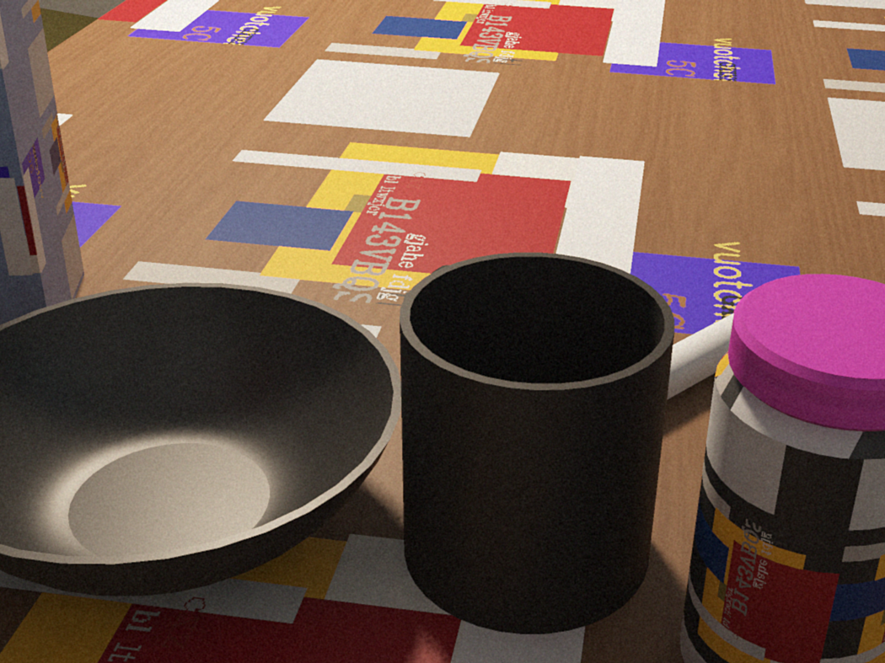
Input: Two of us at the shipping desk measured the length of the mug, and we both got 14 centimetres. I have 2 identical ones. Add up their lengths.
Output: Going by the figure you gave, it's 28 centimetres.
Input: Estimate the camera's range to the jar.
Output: The camera depth at the jar is 34.4 centimetres.
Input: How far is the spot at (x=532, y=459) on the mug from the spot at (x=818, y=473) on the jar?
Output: Between the spot at (x=532, y=459) on the mug and the spot at (x=818, y=473) on the jar, the distance is 9.6 centimetres.
